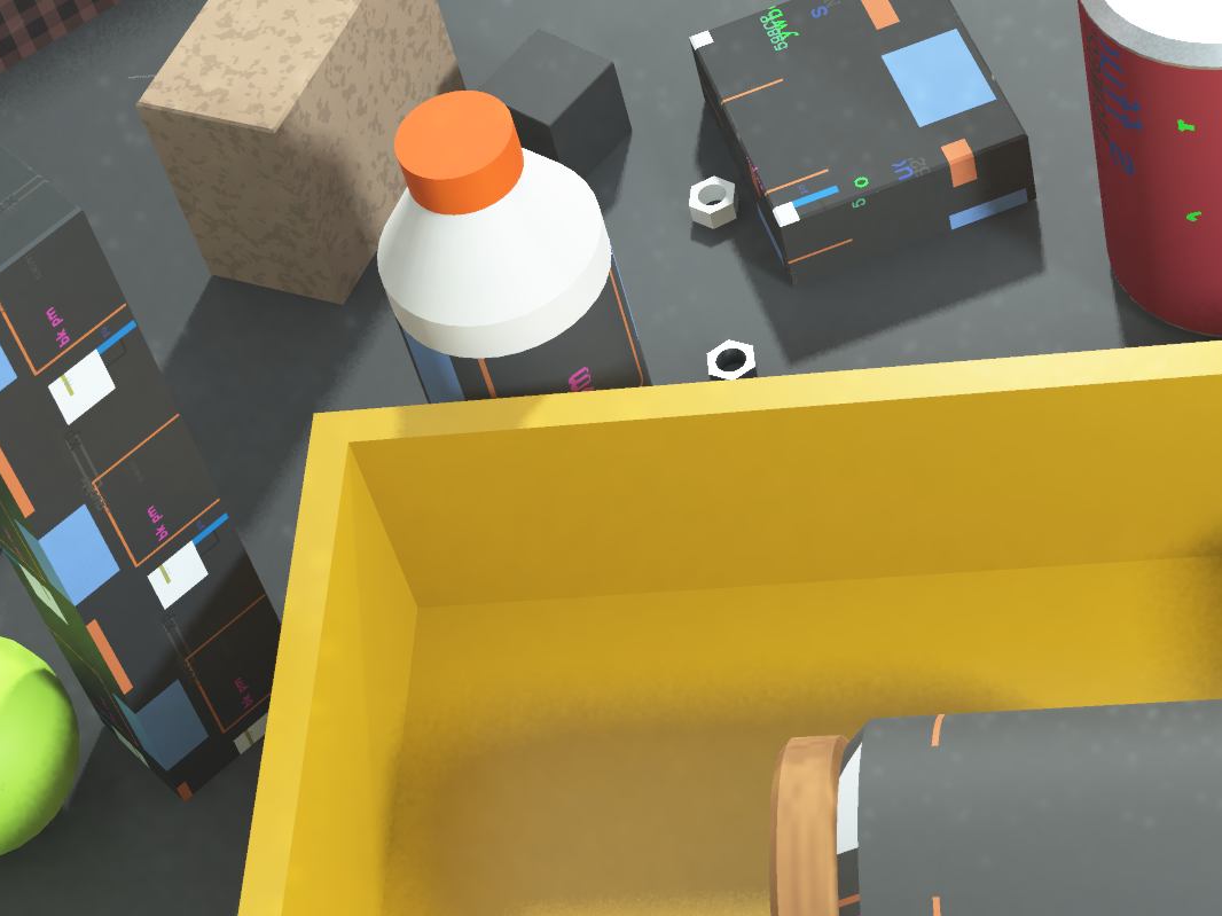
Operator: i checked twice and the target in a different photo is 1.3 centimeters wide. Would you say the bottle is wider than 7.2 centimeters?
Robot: no
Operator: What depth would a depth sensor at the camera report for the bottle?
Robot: 79.1 centimeters
